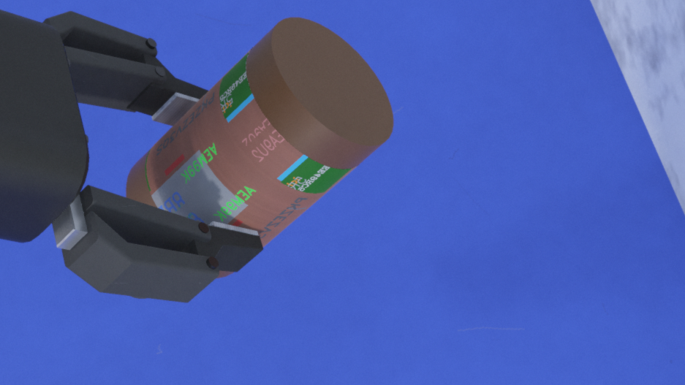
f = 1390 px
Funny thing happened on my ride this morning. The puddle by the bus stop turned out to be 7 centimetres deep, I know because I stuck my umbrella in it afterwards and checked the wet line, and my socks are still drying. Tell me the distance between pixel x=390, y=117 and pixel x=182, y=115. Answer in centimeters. 8.8 centimetres
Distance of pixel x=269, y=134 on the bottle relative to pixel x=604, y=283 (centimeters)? 25.1 centimetres
